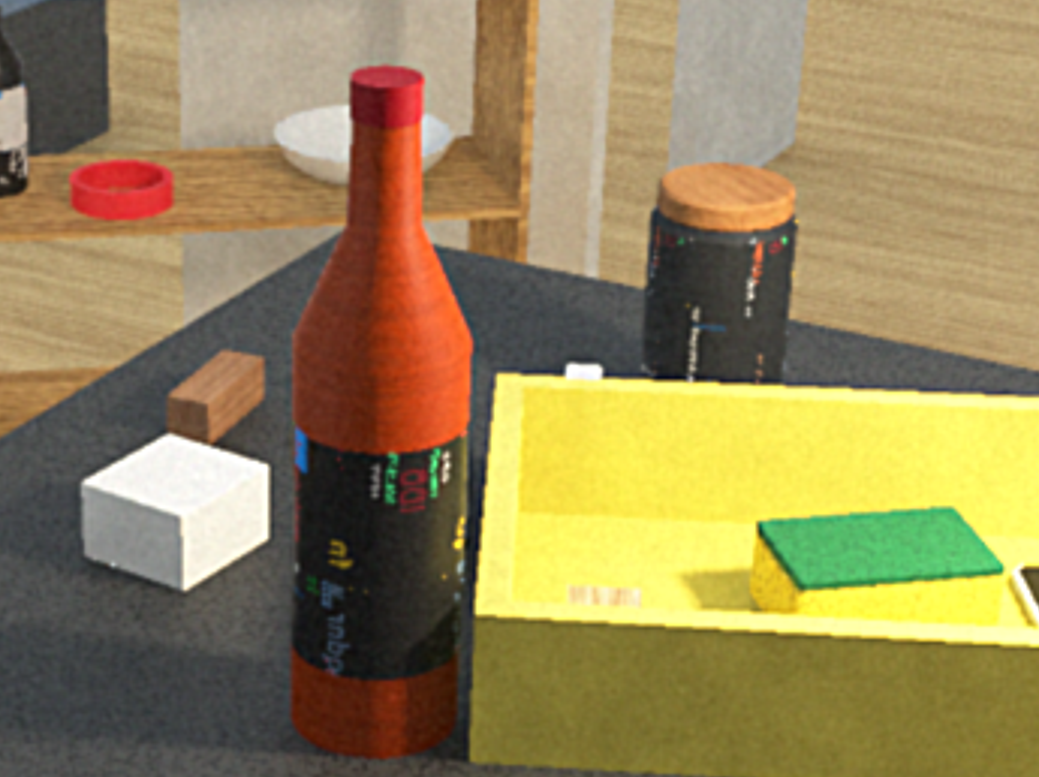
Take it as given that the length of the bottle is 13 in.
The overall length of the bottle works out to 13 in.
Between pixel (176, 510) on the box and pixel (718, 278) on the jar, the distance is 14.3 in.
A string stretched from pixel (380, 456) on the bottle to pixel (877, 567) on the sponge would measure 11.9 in.
